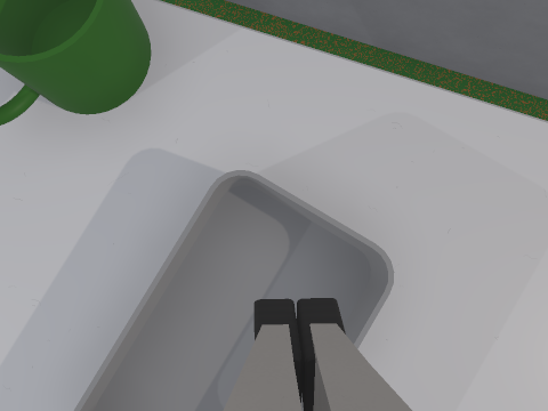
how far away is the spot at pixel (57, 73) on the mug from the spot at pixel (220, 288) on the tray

approximately 14.9 centimeters

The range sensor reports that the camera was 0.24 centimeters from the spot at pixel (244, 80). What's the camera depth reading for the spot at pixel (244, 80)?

About 30.8 centimeters, going by the photo. Is 0.24 centimeters a typo?

